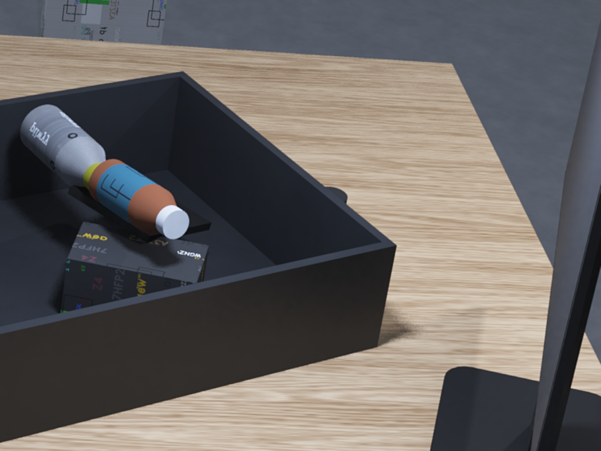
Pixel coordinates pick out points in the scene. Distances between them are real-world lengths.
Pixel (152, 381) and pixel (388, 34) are 3.02 metres apart.
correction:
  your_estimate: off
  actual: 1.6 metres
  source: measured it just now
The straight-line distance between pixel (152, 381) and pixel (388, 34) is 1.6 metres.
